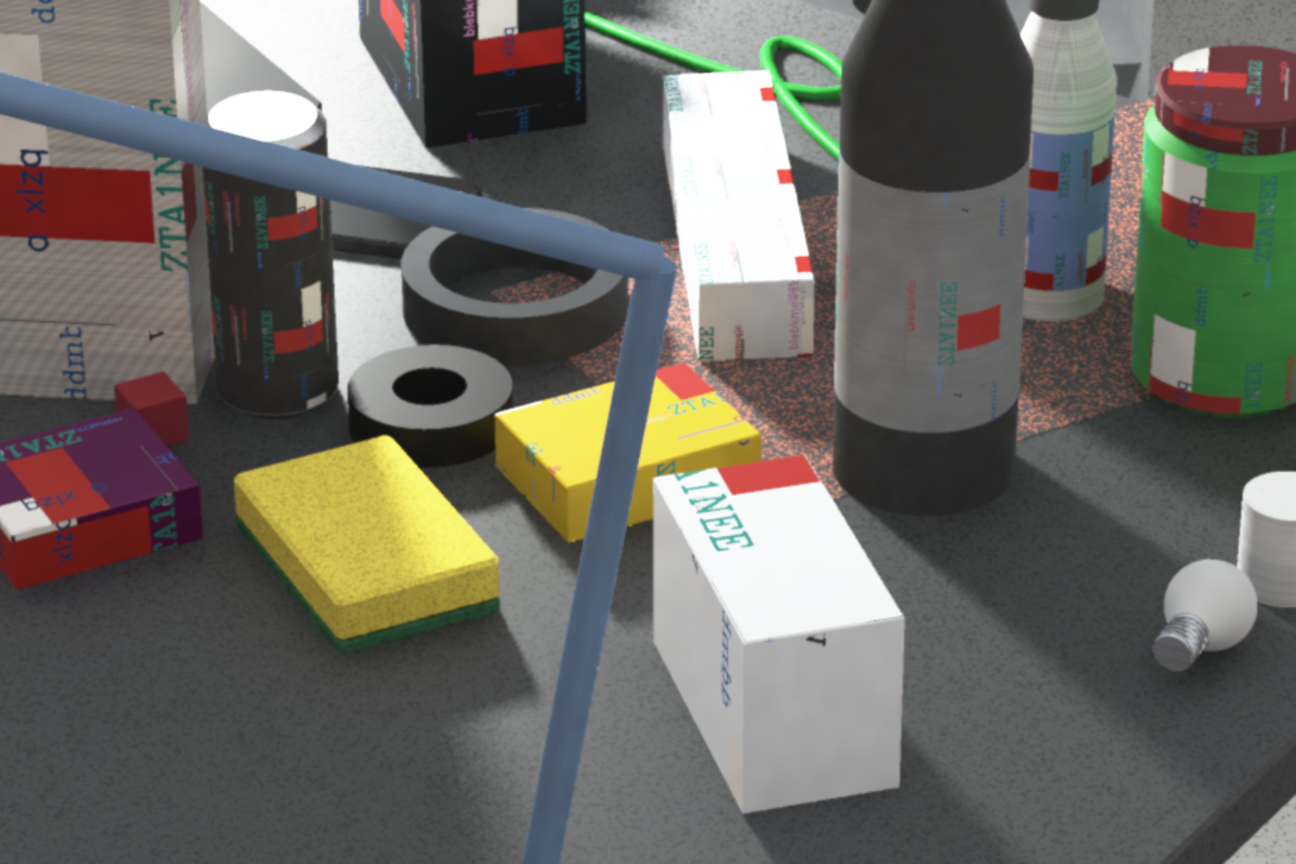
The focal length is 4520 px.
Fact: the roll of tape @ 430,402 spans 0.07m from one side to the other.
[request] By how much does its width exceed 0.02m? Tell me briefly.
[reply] Going by the figure you gave, it's 0.05m.
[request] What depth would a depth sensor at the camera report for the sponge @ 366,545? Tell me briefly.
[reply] The camera sees the sponge @ 366,545 at a depth of 1.82m.
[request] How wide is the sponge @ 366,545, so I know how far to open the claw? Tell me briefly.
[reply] The span of the sponge @ 366,545 from edge to edge is 0.08m.
